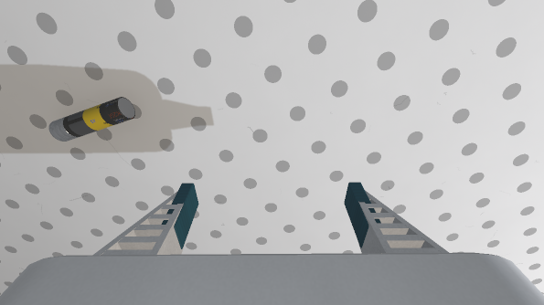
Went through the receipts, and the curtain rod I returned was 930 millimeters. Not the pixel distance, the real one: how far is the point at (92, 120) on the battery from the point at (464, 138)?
around 311 millimeters
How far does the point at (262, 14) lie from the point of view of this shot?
around 162 millimeters
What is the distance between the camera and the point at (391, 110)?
around 196 millimeters
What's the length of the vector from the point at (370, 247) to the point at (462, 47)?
around 171 millimeters
